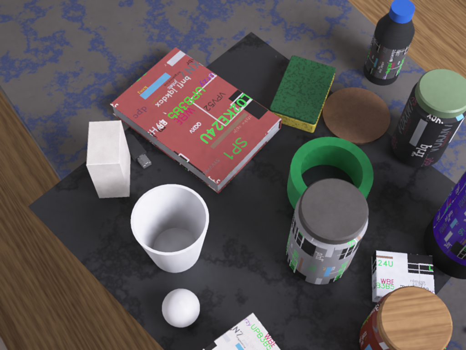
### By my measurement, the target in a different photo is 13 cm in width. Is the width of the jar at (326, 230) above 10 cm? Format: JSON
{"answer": false}

